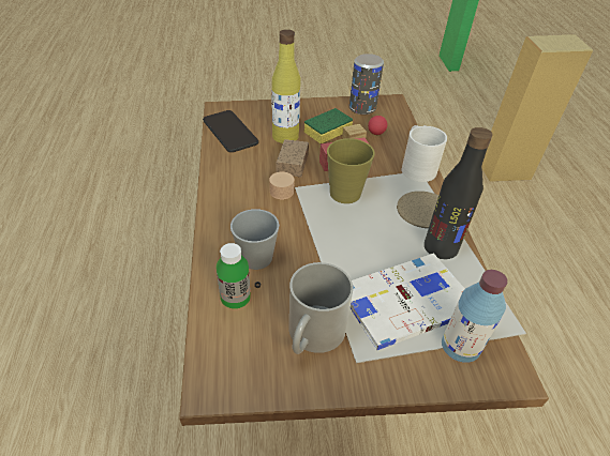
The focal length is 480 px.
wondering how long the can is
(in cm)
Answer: roughly 13 cm
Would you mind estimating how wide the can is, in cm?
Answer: roughly 6.6 cm
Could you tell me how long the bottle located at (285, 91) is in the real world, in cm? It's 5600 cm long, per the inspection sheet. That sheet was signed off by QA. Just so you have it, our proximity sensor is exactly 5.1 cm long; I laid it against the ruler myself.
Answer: About 22.3 cm, going by the photo. Is 5600 cm a typo?
